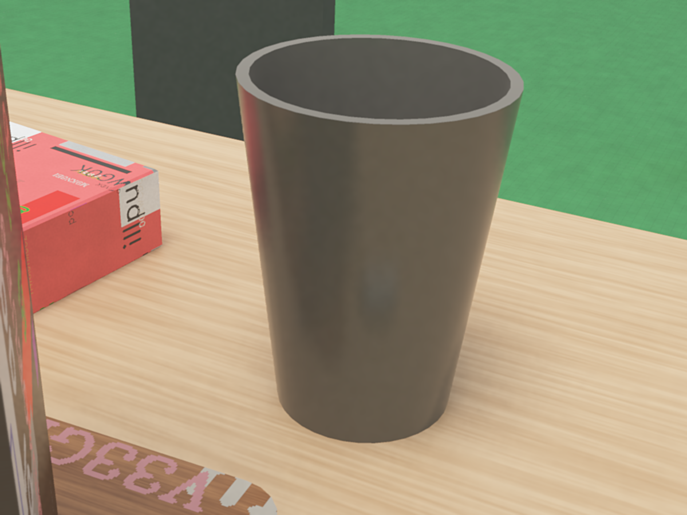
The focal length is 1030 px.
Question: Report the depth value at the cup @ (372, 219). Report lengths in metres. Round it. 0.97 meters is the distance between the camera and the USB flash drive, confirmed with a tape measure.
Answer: 0.23

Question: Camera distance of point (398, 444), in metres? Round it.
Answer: 0.26

